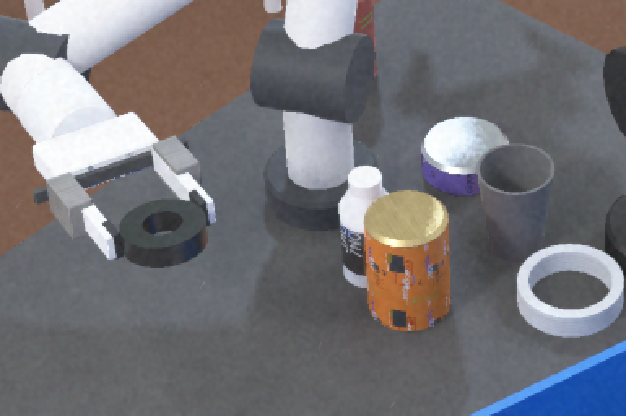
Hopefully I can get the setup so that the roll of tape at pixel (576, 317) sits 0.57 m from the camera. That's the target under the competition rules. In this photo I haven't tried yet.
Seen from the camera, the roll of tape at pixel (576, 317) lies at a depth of 1.99 m.
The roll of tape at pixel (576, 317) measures 0.09 m across.
